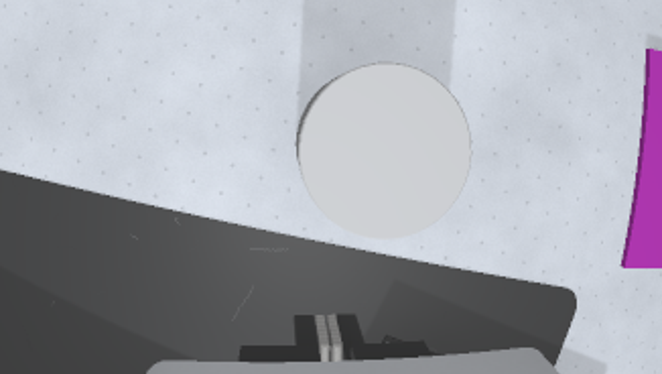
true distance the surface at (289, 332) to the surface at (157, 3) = 5.5 in
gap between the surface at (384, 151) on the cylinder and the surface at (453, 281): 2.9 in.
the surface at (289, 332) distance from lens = 7.9 in
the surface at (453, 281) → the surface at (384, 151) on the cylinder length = 2.9 in
